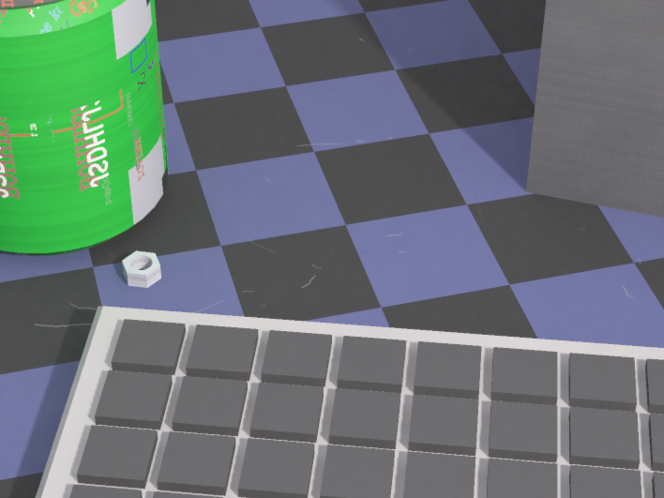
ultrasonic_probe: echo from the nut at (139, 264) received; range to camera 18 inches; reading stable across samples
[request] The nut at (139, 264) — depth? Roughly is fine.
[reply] 18 inches
